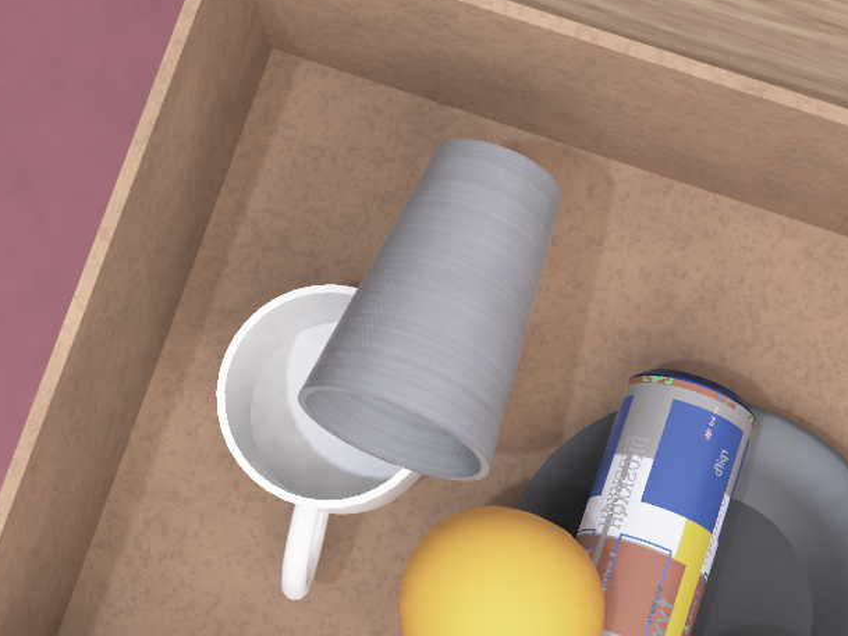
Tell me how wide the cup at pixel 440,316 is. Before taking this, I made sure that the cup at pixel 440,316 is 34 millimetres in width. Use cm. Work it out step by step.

Real span ≈ 3.4 cm, as given
So the width is 3.4 cm.
